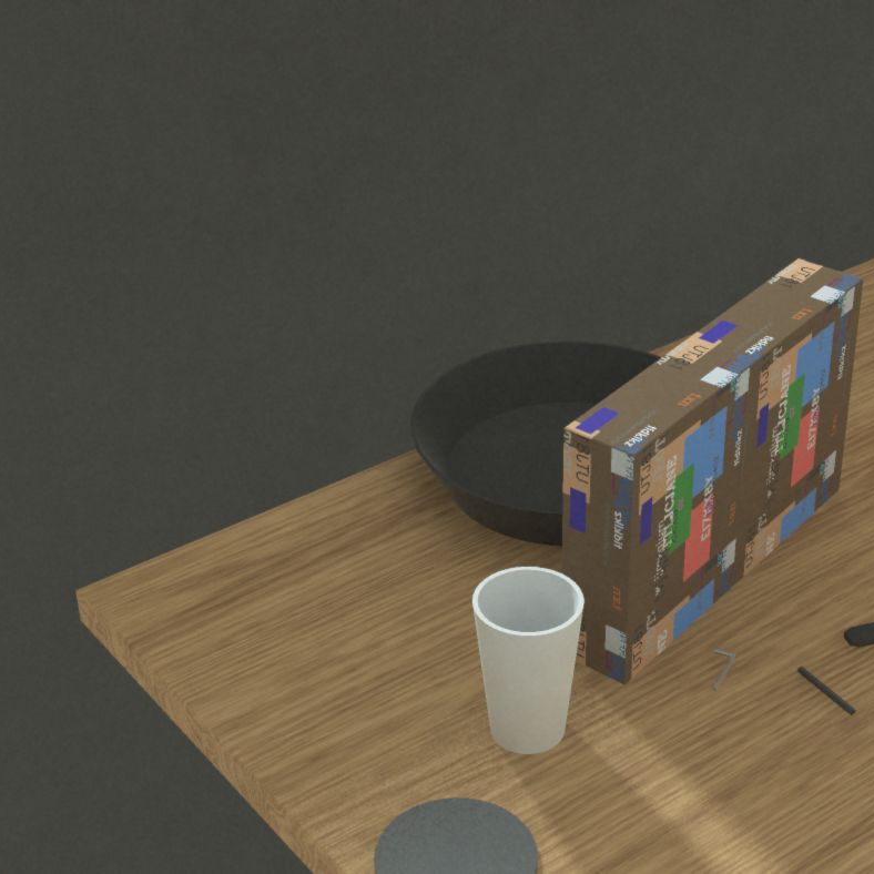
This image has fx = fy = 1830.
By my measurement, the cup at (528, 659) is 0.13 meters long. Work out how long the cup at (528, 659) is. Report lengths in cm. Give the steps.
True size = 13.0 cm, as given
So the length is 13.0 cm.
